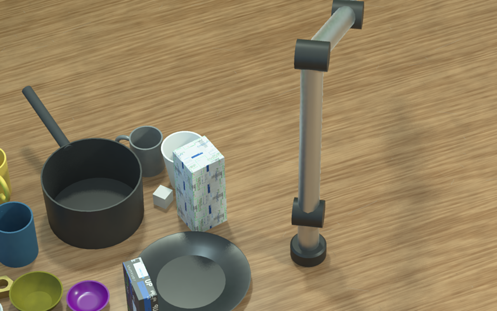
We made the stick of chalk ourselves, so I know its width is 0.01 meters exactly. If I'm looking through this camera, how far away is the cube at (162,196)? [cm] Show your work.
Actual size ≈ 4.1 cm
Opposite edges: (154, 193), (172, 201)
Size in the image = √((172 - 154)² + (201 - 193)²) = 20 px
Focal length ≈ 1740 px
Depth = focal length × actual size / size in the image = 1740 × 4.1 / 20 = 356.7 cm
